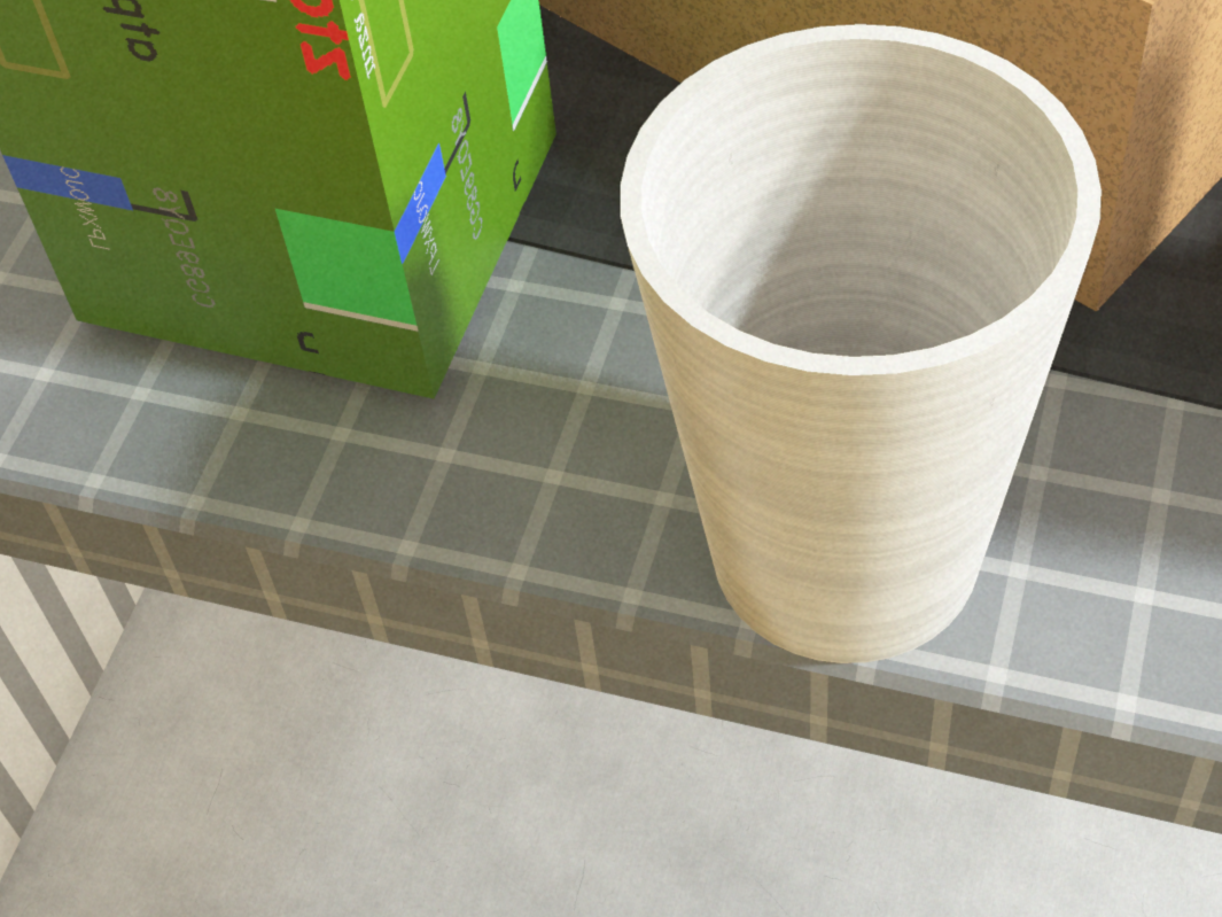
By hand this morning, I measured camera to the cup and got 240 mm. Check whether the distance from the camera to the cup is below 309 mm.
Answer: yes
